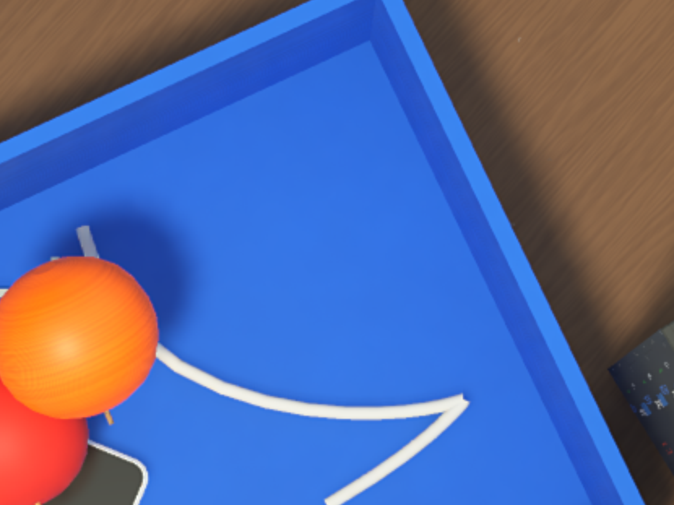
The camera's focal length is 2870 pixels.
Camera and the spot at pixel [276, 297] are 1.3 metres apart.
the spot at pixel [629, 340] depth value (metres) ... 1.3
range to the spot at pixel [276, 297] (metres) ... 1.3
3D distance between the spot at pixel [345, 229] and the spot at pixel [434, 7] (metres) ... 0.1
